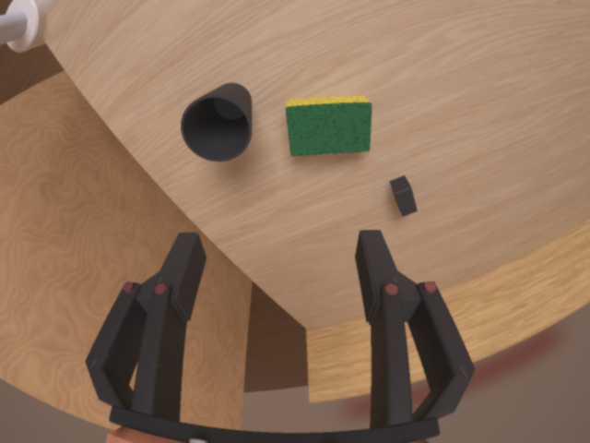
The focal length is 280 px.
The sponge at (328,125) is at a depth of 31.8 cm.
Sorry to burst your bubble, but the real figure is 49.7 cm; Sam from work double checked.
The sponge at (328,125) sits 49.7 cm from the camera.
